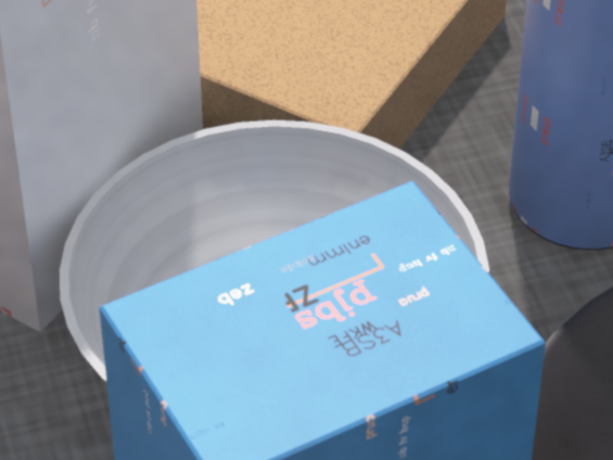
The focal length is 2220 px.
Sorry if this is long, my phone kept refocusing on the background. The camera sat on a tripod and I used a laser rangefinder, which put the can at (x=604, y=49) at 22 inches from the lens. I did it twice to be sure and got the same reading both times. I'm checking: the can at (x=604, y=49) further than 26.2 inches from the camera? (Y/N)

N.

